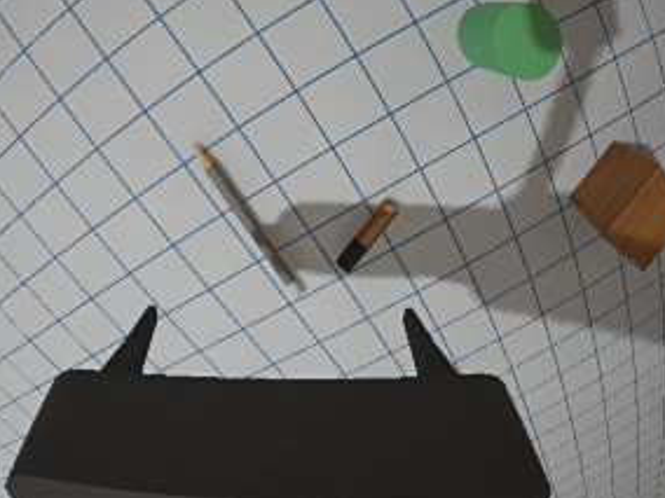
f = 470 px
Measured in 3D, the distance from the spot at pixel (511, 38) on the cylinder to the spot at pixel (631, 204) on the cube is 11 cm.
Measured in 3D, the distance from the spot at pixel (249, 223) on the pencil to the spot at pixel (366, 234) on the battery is 6.2 cm.
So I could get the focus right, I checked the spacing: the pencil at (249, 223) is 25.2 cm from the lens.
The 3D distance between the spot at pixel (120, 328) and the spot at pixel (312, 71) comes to 20.1 cm.
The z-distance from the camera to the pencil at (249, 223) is 25.2 cm.
